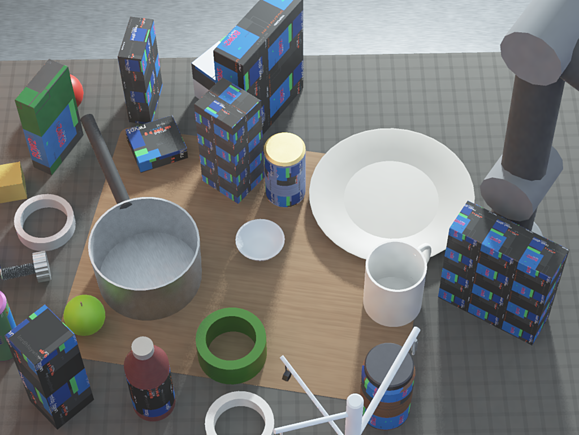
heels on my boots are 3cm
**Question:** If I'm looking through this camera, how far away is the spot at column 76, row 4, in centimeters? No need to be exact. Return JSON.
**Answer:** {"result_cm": 339}

